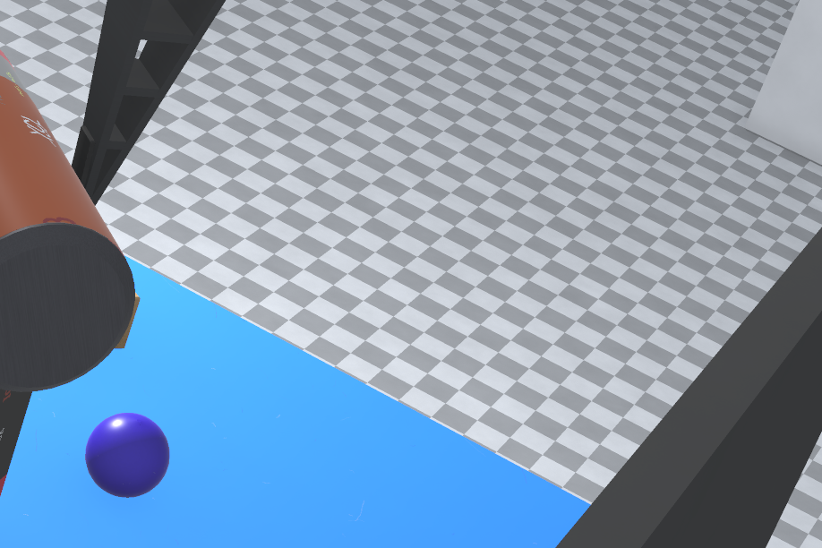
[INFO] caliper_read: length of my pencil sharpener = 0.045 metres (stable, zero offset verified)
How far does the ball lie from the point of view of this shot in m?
1.192

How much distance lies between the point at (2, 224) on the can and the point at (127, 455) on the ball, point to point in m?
0.517

